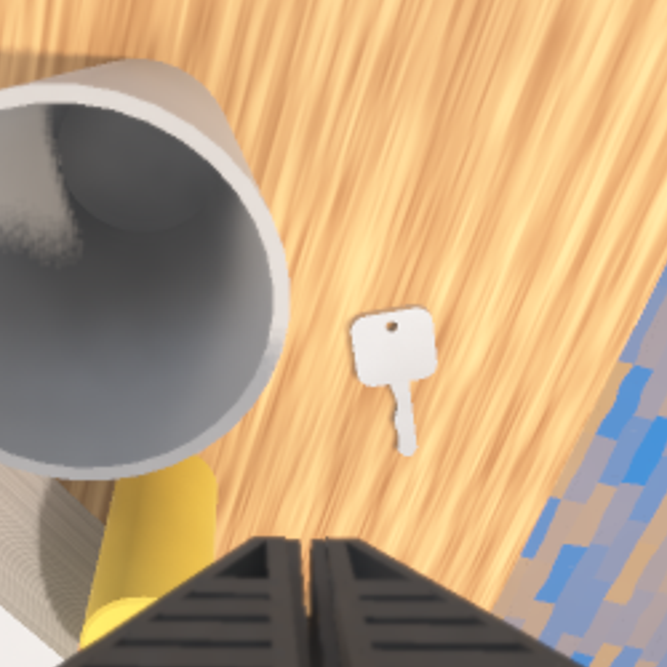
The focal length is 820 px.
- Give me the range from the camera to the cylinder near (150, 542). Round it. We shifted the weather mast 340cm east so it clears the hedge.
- 24cm
